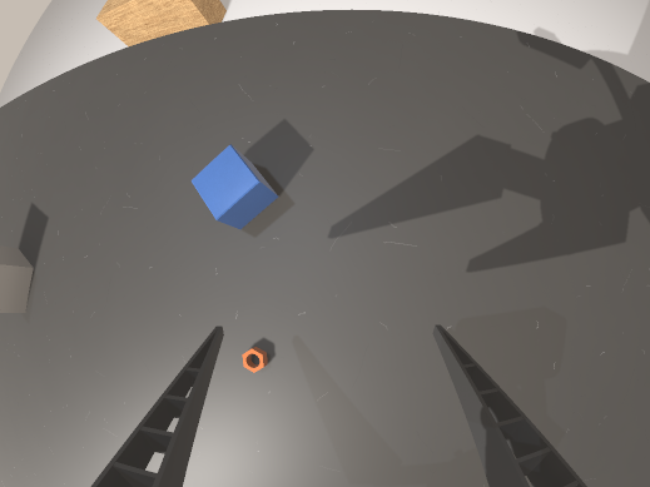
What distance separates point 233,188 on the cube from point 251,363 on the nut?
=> 10.2 cm
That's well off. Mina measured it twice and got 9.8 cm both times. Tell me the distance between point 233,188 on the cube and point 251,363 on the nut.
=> 9.8 cm
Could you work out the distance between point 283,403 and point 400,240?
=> 11.2 cm
